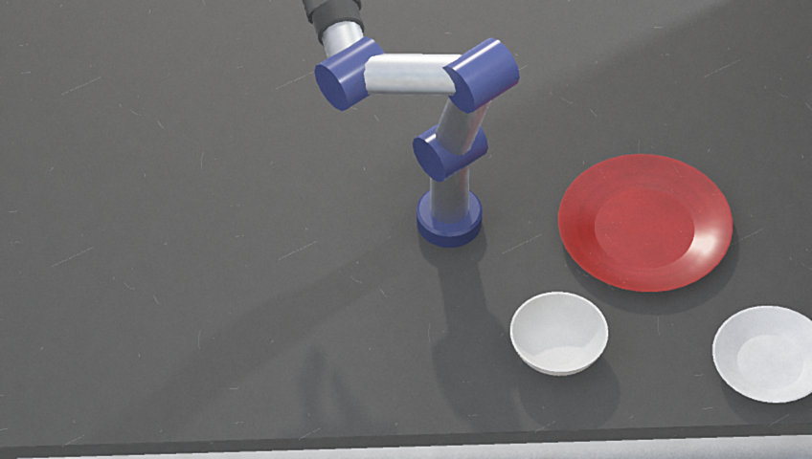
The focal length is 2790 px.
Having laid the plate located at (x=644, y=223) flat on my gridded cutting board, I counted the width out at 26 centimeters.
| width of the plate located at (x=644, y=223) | 26 centimeters |
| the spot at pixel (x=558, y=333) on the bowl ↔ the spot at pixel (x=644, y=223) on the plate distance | 24 centimeters |
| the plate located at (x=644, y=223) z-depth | 420 centimeters |
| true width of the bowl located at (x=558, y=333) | 13 centimeters |
